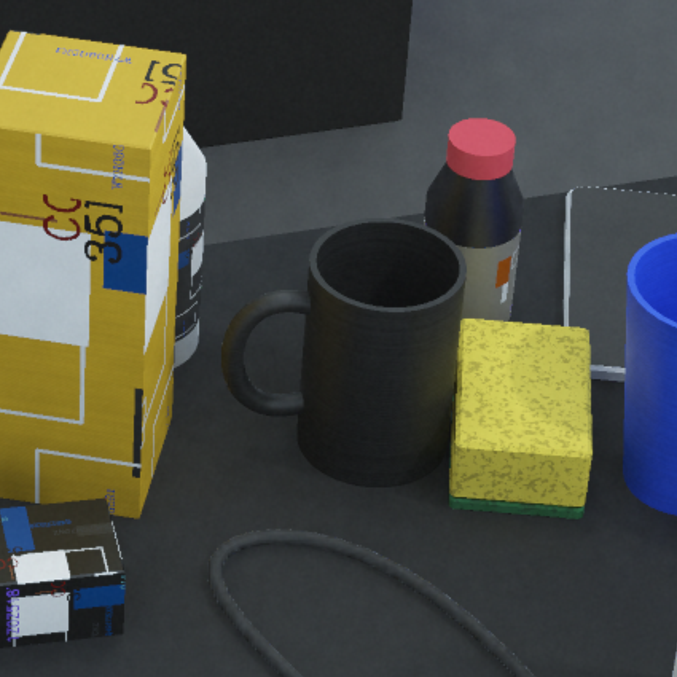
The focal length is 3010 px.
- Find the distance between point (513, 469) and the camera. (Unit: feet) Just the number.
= 4.3
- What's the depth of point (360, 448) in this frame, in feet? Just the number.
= 4.3
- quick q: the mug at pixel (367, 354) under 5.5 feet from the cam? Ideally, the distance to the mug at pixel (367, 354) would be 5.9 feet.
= yes
